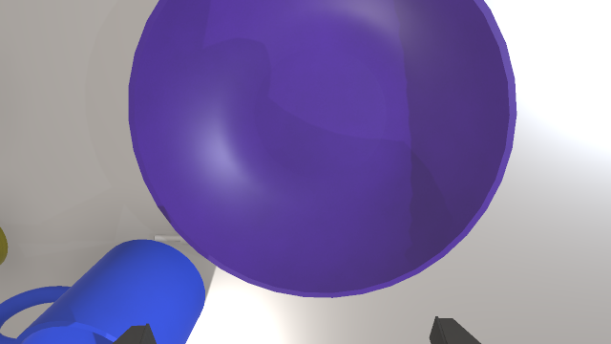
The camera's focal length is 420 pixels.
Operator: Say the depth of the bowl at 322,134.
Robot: Approx. 23.1 cm
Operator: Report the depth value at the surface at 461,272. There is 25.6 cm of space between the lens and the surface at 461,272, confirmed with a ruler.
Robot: 25.6 cm
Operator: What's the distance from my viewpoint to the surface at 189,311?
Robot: Approx. 24.9 cm
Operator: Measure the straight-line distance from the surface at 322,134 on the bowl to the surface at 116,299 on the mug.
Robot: Approx. 13.7 cm
